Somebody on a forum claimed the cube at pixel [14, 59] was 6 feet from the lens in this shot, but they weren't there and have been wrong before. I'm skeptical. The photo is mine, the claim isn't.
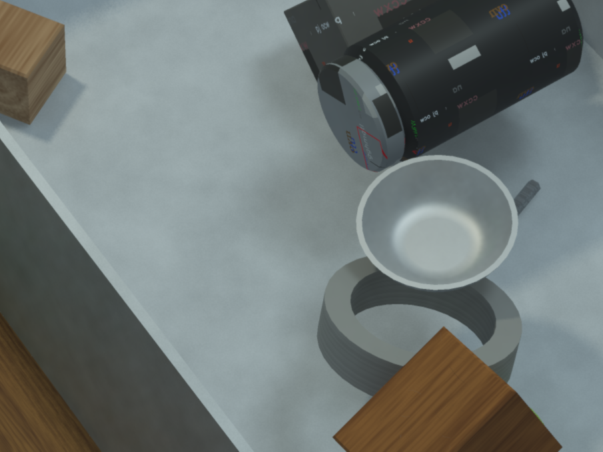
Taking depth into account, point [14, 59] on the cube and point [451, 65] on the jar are 0.8 feet apart.
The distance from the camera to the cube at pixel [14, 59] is 4.4 feet.
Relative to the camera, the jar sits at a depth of 4.2 feet.
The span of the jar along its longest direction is 0.5 feet.
